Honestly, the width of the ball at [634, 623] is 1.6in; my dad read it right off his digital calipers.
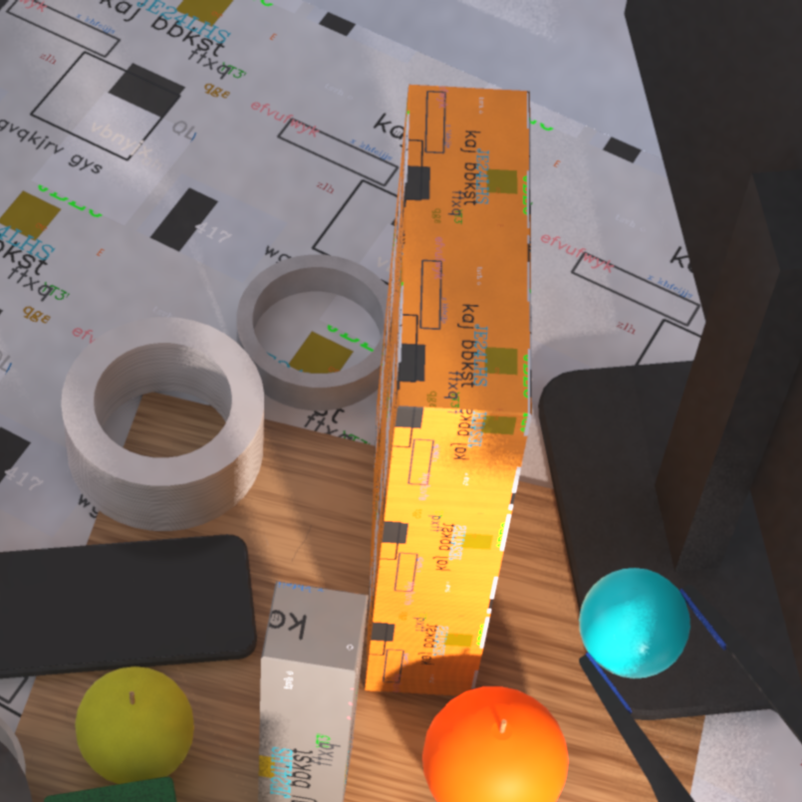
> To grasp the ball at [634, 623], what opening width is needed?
1.6in
